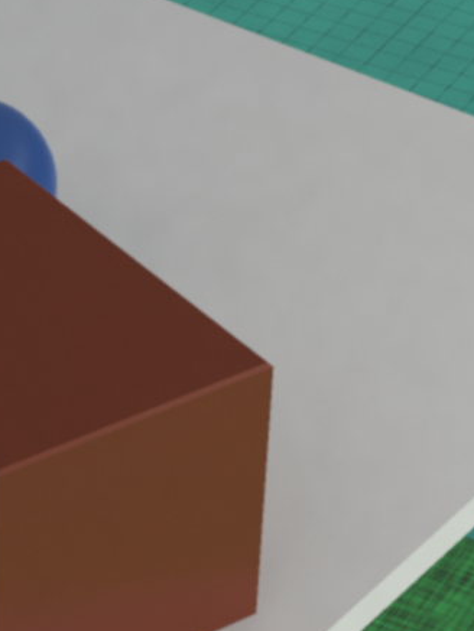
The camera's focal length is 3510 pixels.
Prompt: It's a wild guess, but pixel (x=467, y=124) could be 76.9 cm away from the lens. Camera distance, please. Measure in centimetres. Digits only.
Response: 85

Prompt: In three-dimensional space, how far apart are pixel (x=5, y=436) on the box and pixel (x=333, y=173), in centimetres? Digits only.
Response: 21.4

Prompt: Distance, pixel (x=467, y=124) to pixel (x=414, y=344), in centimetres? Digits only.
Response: 9.7

